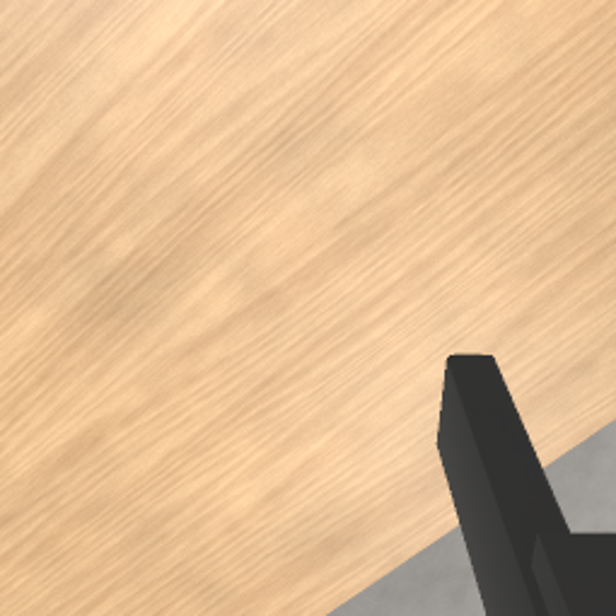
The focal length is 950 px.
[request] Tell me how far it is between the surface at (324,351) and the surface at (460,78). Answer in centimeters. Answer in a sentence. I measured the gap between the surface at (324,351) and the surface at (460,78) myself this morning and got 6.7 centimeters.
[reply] The segment joining the surface at (324,351) and the surface at (460,78) has a length of 6.7 centimeters.
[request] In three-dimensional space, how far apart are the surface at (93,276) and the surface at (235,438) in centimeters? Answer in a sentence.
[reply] The vector from the surface at (93,276) to the surface at (235,438) has a length of 5.3 centimeters.
